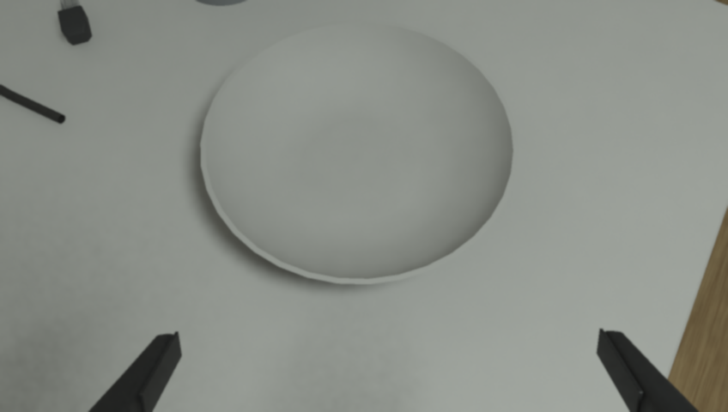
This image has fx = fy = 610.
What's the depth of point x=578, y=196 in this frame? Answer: Around 0.385 m.
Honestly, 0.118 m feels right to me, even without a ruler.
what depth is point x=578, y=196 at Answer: Around 0.385 m.
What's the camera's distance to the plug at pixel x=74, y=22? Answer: Around 0.437 m.
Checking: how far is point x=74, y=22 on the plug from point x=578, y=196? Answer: Around 0.369 m.
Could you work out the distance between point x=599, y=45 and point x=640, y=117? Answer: Around 0.066 m.
